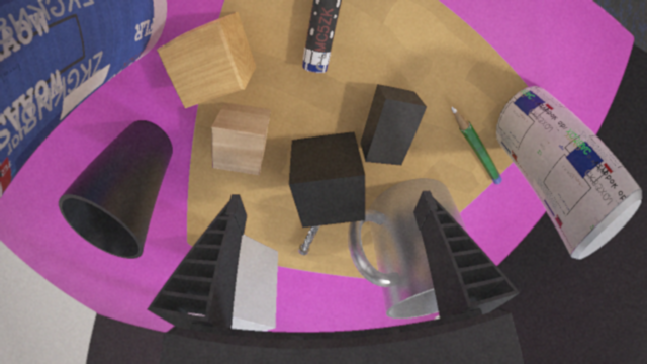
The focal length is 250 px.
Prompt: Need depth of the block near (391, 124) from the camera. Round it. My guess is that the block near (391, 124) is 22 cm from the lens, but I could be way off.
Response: Estimated at 15 cm.

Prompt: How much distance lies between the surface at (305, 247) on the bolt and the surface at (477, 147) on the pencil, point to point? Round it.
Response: That's roughly 19 cm.

